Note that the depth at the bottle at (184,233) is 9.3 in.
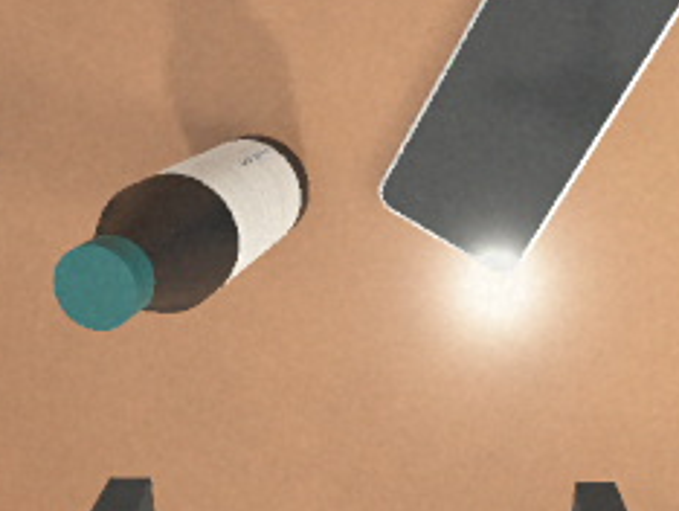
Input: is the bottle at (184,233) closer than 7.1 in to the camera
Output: No
